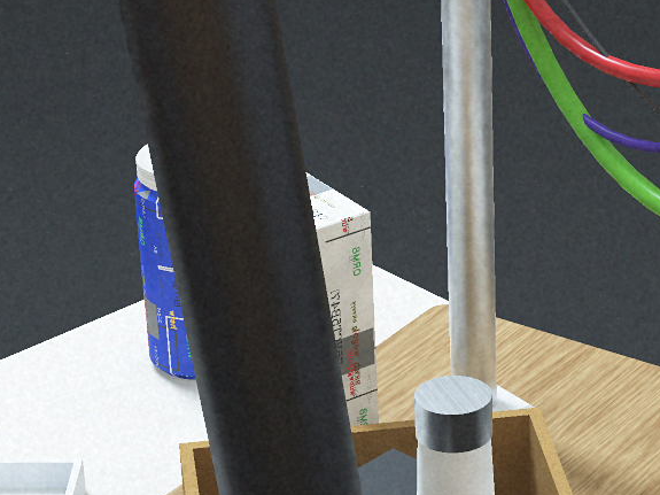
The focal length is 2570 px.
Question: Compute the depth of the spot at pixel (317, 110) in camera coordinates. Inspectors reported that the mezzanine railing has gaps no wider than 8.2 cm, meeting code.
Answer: 391.1 cm

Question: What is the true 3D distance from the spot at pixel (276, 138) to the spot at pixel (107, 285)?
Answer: 259.4 cm

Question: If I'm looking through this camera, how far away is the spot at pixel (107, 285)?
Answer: 342.7 cm

